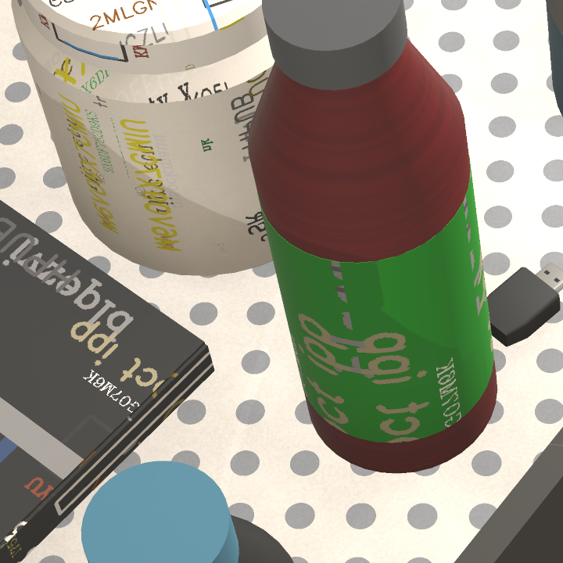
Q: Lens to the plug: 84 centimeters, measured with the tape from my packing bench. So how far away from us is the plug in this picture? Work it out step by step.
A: Distance from the camera ≈ 84.0 cm (your figure)
There's nothing to calculate: the depth is 84.0 cm.
